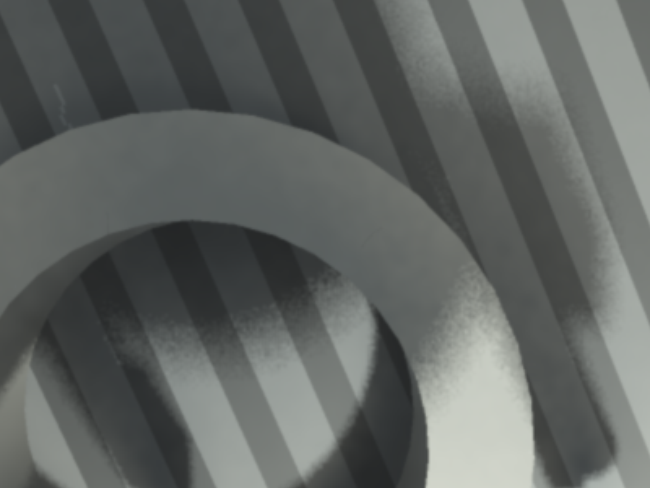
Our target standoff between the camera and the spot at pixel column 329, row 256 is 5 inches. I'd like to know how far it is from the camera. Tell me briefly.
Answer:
4 inches, roughly.
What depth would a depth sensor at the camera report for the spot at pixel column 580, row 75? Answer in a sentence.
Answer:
It's about 5 inches away.
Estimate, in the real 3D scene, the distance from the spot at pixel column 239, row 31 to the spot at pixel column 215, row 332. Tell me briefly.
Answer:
Estimated: 2 inches.
